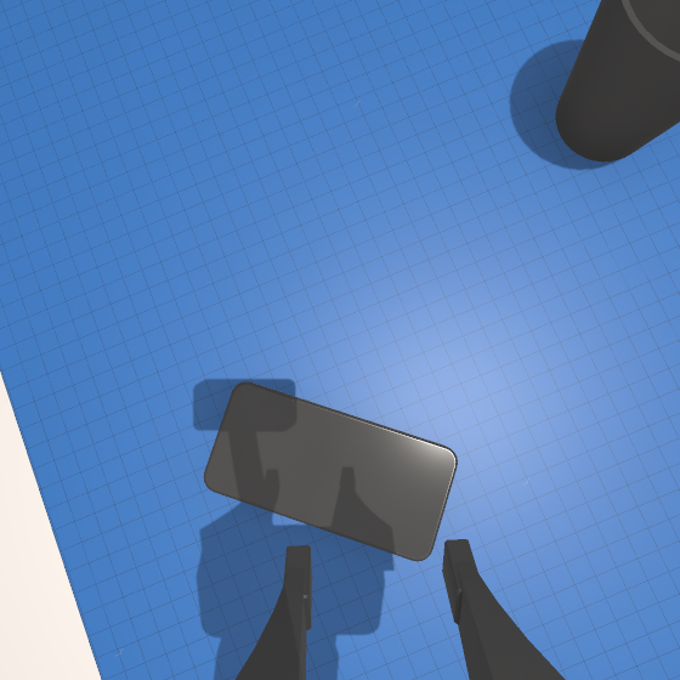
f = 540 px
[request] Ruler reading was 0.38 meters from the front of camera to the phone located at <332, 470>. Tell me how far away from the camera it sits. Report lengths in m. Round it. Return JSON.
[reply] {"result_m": 0.38}
